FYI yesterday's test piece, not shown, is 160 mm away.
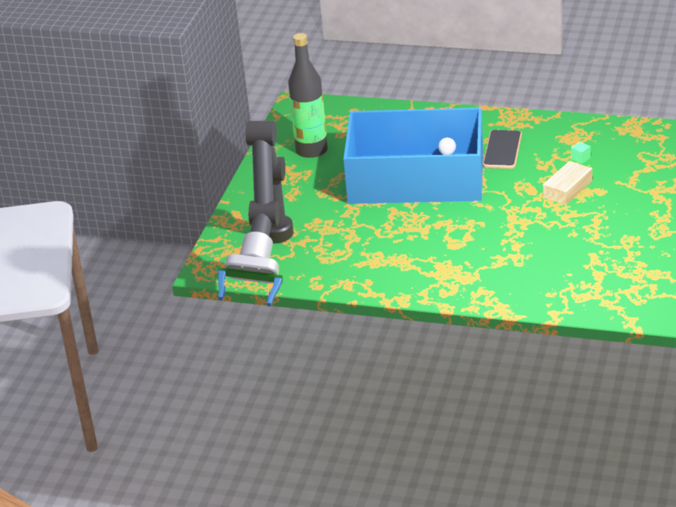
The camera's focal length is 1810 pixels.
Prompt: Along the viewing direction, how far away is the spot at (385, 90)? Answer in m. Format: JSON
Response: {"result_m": 5.67}

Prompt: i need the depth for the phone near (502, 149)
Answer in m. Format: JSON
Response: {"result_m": 4.18}

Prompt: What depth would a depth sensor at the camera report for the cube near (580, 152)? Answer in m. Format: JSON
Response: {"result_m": 4.1}

